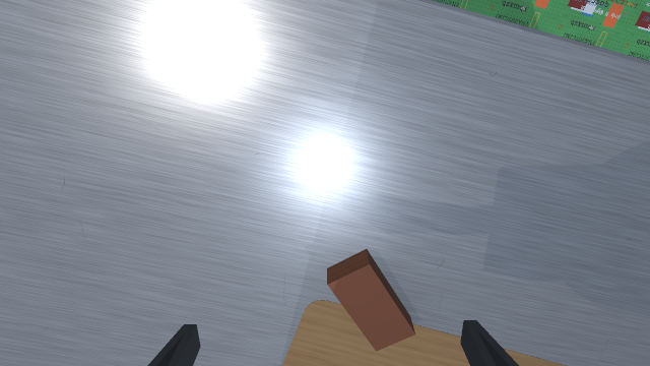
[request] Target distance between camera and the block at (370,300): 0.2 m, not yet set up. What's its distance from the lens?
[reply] 0.231 m
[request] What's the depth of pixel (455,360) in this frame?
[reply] 0.274 m
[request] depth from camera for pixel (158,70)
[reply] 0.194 m
